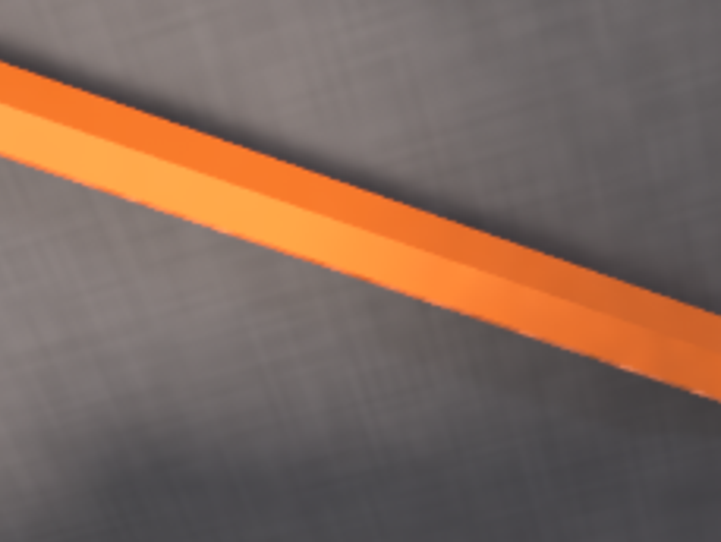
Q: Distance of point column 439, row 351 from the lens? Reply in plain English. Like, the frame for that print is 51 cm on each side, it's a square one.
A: 11.2 cm or so.
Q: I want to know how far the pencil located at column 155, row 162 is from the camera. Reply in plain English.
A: 9.3 cm, roughly.
